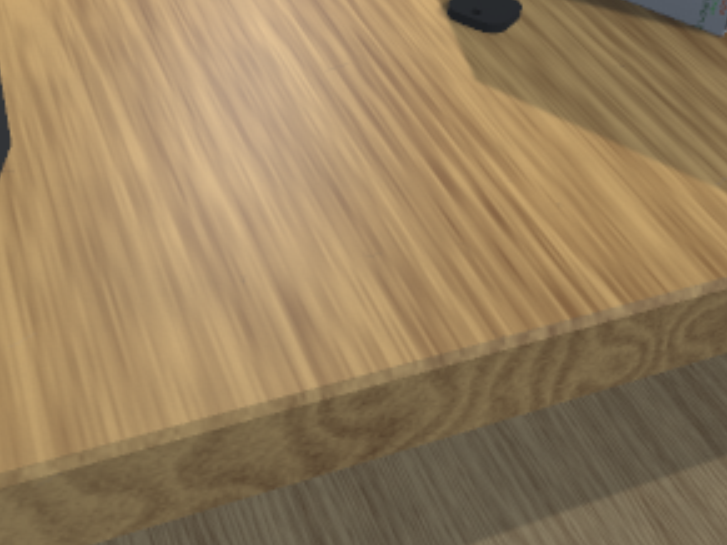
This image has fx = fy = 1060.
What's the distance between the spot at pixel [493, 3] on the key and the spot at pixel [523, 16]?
Taking depth into account, the spot at pixel [493, 3] on the key and the spot at pixel [523, 16] are 11 millimeters apart.

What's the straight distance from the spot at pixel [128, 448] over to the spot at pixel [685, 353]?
Between the spot at pixel [128, 448] and the spot at pixel [685, 353], the distance is 141 millimeters.

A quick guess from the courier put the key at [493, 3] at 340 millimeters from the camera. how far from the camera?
In camera coordinates, the key at [493, 3] has a depth of 343 millimeters.

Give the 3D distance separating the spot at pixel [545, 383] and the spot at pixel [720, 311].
From the spot at pixel [545, 383] to the spot at pixel [720, 311] it is 49 millimeters.

